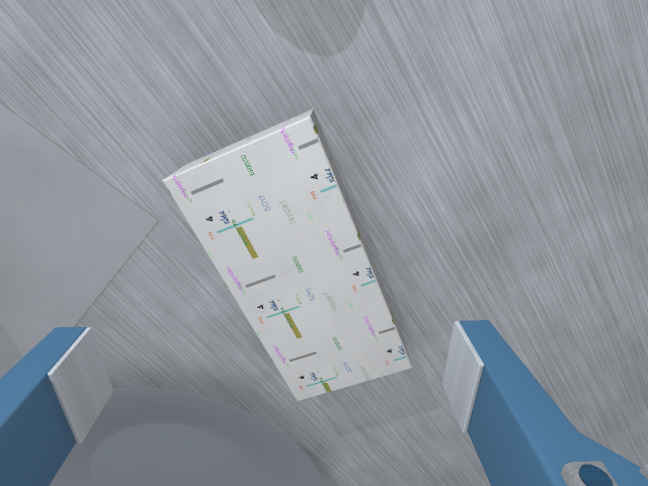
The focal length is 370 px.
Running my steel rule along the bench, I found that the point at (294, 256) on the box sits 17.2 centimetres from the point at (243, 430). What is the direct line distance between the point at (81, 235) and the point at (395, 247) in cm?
19.4 cm
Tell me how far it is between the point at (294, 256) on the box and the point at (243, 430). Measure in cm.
17.2 cm
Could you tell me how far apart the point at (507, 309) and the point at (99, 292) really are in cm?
27.3 cm
